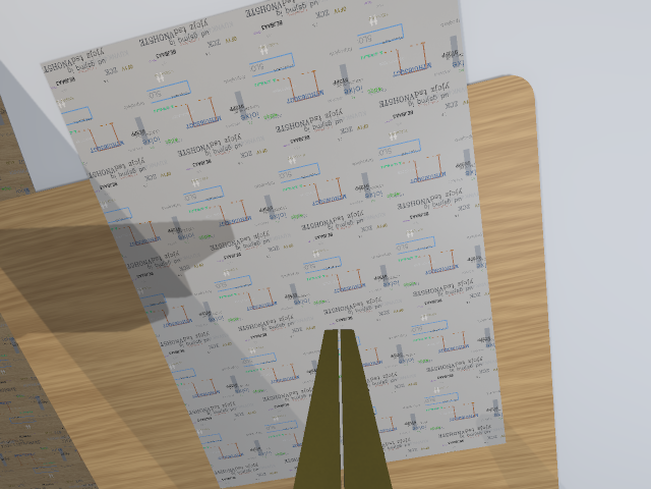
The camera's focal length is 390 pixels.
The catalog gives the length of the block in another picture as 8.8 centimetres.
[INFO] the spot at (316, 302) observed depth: 23.9 centimetres
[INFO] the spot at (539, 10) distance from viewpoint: 18.9 centimetres
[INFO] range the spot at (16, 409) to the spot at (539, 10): 193.8 centimetres
